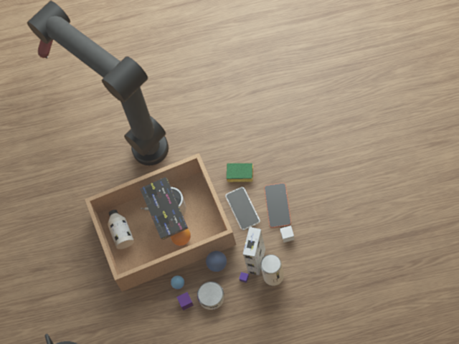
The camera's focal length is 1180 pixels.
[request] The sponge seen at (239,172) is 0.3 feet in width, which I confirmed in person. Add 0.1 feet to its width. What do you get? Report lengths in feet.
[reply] 0.4 feet.
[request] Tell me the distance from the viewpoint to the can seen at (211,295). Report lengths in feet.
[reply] 13.1 feet.
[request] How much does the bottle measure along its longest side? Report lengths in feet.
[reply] 0.5 feet.
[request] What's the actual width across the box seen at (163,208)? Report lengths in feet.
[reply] 0.3 feet.
